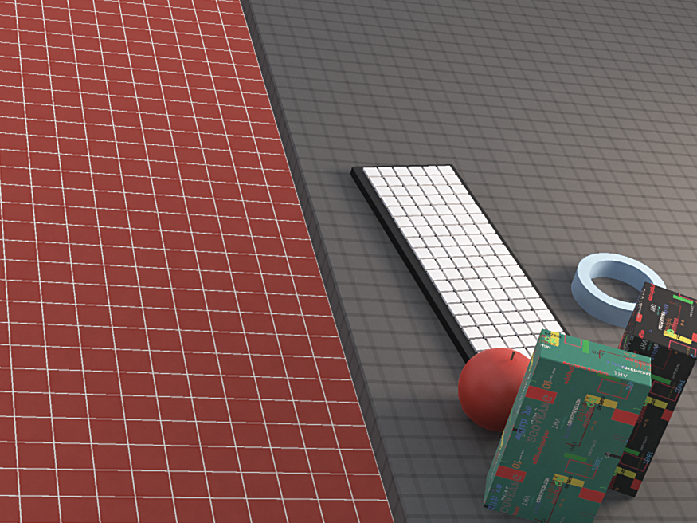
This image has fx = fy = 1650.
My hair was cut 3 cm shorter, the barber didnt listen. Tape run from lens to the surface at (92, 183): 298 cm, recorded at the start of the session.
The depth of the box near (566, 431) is 134 cm.
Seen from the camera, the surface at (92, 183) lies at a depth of 298 cm.
